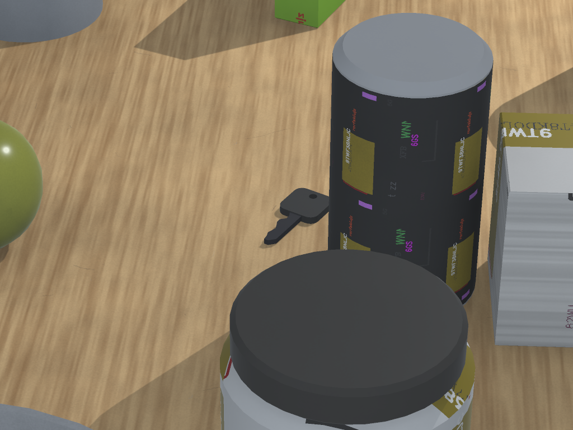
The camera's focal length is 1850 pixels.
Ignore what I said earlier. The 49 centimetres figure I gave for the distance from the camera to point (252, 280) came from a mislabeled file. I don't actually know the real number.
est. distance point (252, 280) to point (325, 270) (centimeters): 2.5
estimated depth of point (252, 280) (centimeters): 62.5
